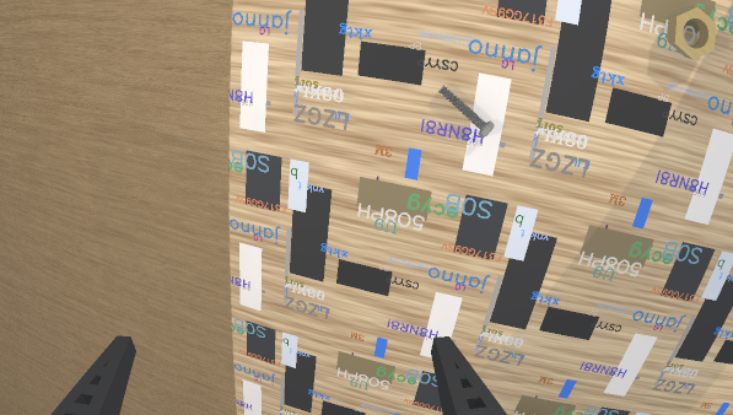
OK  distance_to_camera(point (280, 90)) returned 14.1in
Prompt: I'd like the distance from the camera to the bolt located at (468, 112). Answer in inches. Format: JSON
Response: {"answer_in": 12.6}

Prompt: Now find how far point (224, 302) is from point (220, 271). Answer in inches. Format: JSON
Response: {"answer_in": 6.2}

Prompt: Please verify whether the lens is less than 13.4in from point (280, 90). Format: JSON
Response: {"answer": false}

